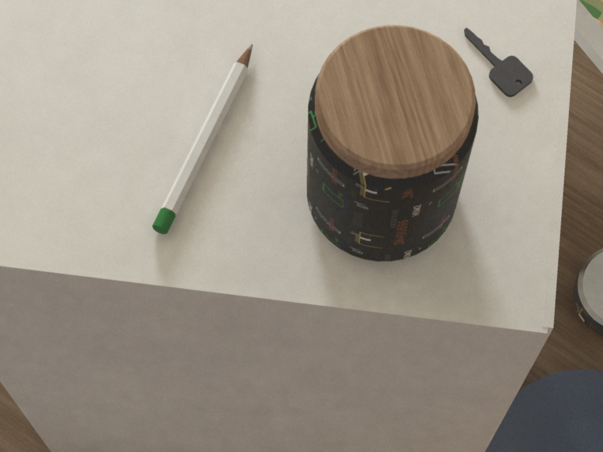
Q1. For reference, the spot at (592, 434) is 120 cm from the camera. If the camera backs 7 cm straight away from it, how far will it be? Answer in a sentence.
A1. It works out to 127 cm.

